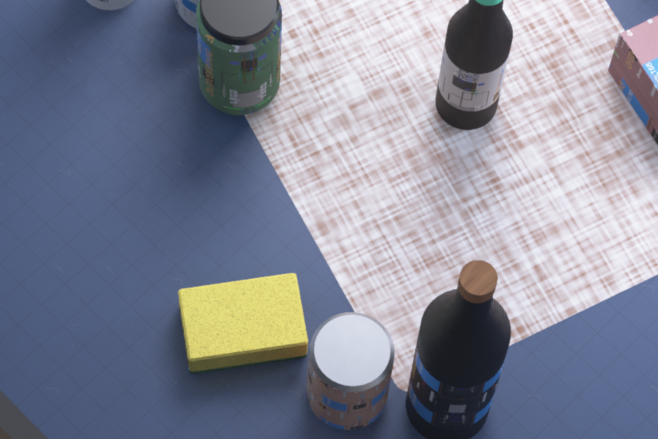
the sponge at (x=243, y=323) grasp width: 8cm
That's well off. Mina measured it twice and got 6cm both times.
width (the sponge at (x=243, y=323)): 6cm
